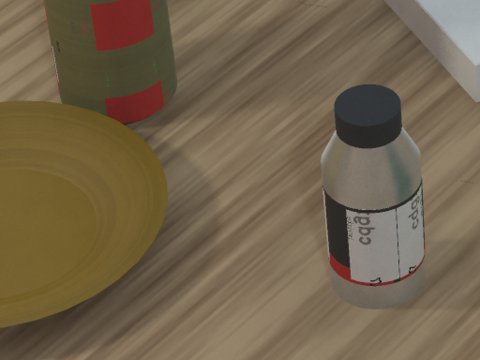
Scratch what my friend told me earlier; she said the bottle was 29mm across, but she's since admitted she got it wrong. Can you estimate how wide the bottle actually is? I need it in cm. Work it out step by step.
Depth: about 101.1 cm
Opposite edges: (324, 200), (422, 193)
Size in the image = sqrt((422 - 324)^2 + (200 - 193)^2) = 98 px
Focal length: about 2220 px
Real size = depth * size in the image / focal length = 101.1 * 98 / 2220 = 4.5 cm
